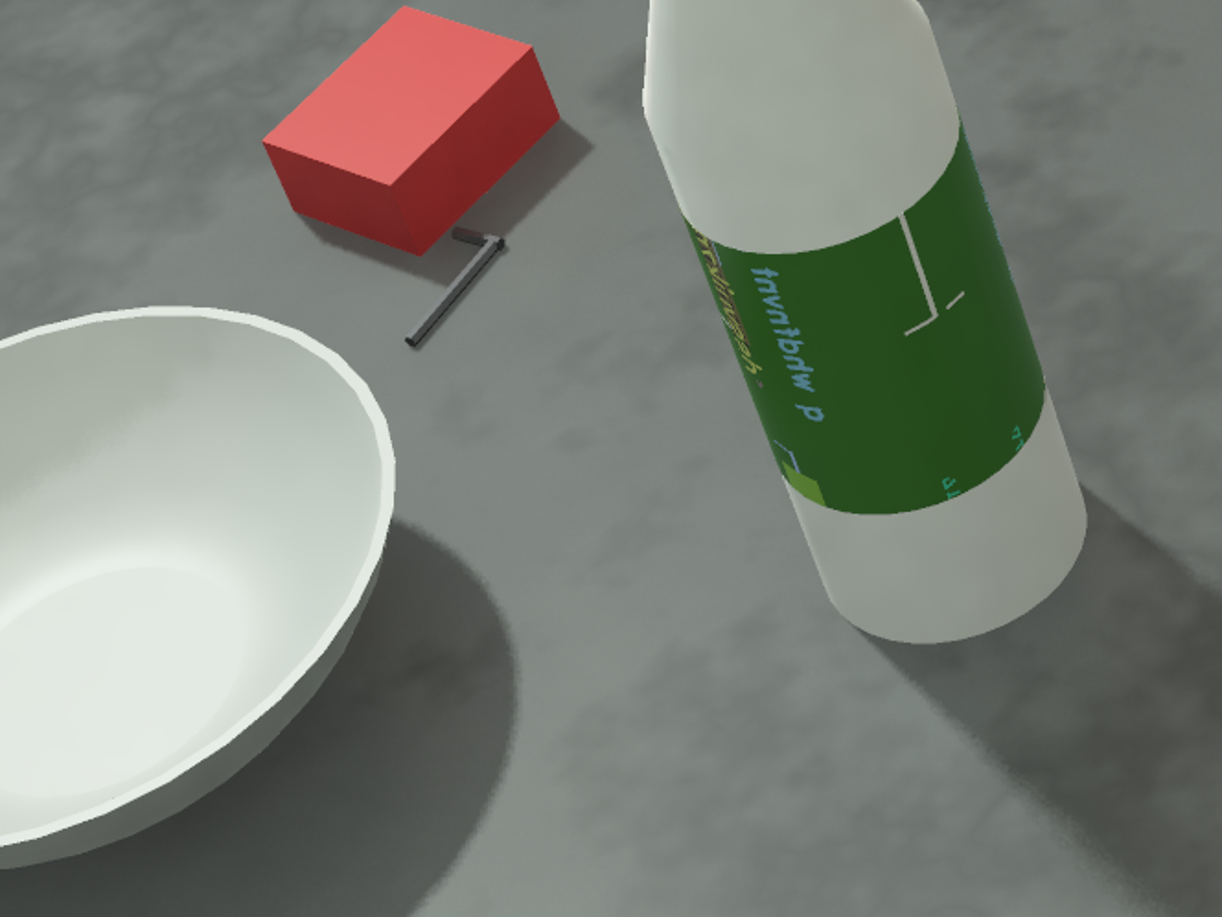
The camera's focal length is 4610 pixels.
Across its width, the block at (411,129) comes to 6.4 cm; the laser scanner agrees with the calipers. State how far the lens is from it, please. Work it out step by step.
True size ≈ 6.4 cm (given)
Edge pixels: (320, 219), (502, 37)
Apparent size = √((502 - 320)² + (219 - 37)²) = 257 px
Distance from the camera = focal length · true size / apparent size = 4610 · 6.4 / 257 = 114.8 cm
